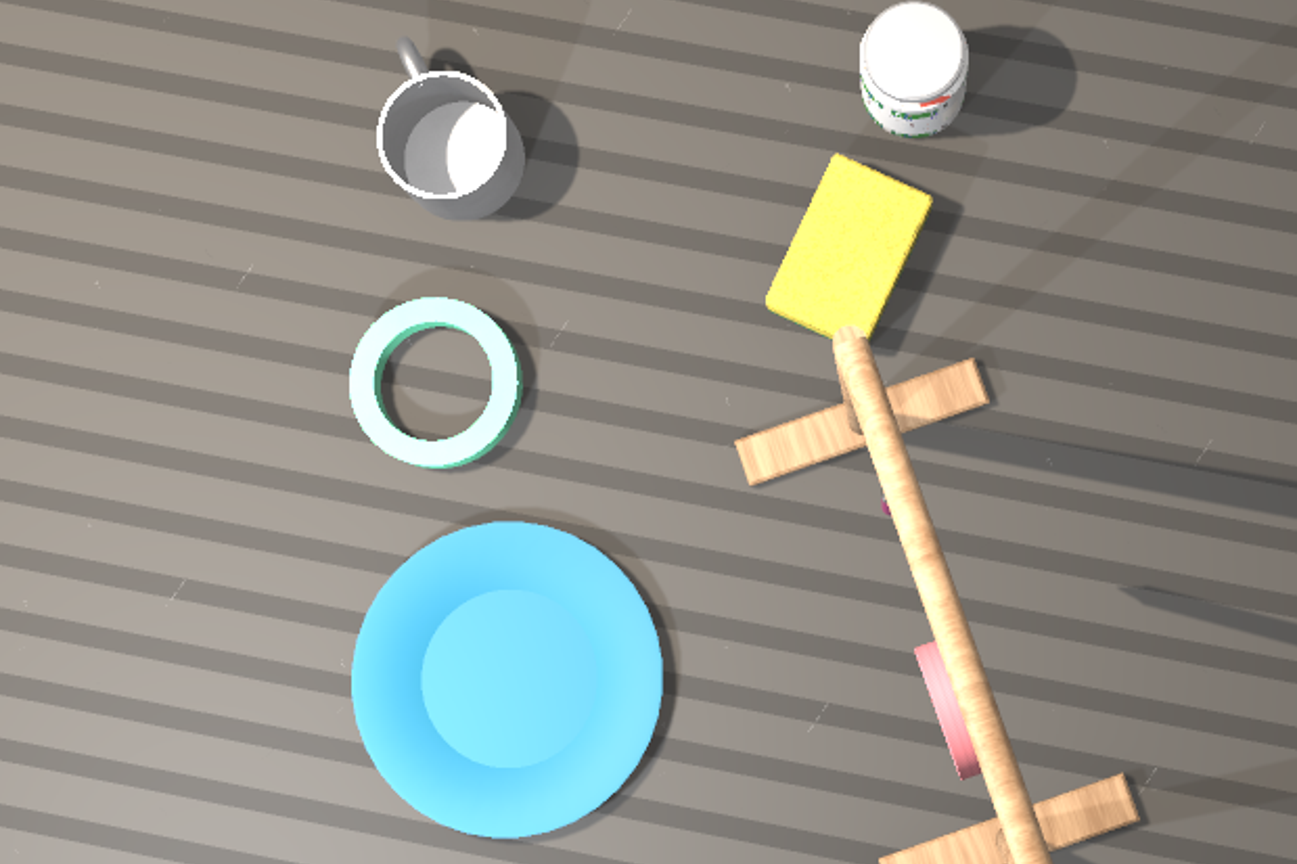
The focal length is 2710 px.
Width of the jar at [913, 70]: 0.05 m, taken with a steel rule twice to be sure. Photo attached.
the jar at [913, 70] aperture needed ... 0.05 m
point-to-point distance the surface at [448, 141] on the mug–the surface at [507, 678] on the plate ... 0.27 m
